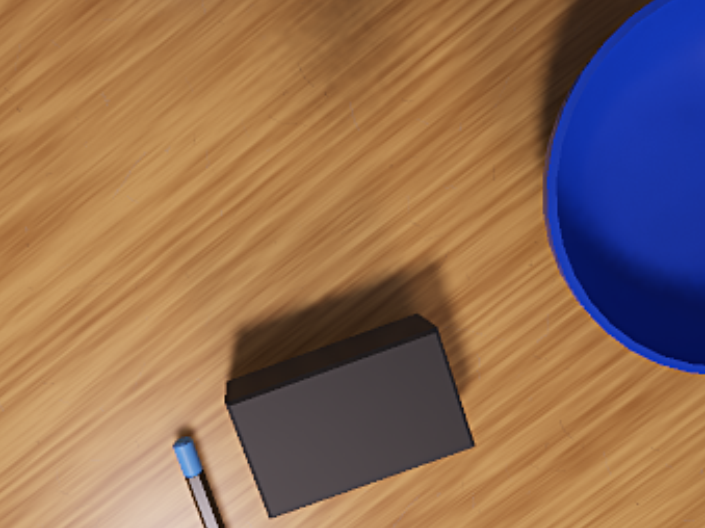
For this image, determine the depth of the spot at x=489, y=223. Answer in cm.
About 27.2 centimeters.

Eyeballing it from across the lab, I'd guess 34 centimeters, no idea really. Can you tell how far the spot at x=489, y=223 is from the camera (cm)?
About 27.2 centimeters.

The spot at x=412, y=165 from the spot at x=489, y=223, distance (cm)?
About 3.6 centimeters.

